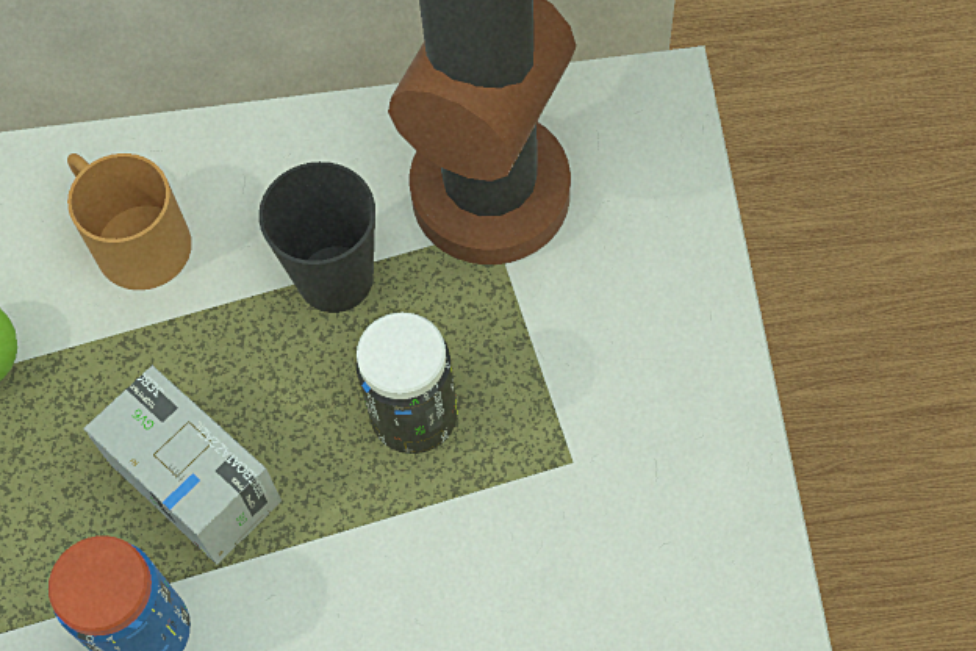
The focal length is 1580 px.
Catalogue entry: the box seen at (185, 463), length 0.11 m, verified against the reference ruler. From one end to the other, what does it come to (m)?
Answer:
0.11
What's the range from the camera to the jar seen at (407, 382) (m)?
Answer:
0.89
